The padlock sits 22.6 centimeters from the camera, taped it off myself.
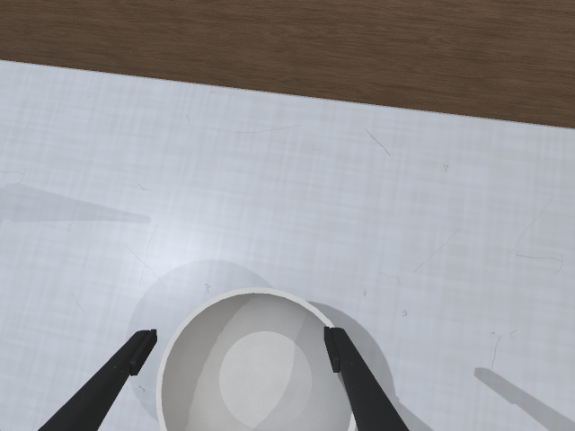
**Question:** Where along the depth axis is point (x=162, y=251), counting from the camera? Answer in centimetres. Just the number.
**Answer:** 29.2

